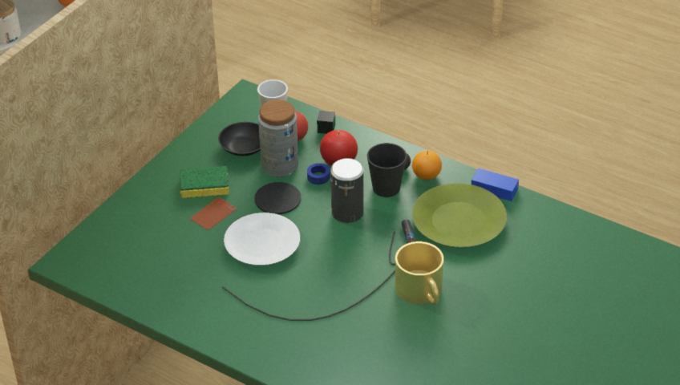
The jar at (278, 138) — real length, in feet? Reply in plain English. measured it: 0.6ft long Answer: The overall length of the jar at (278, 138) works out to 0.6ft.
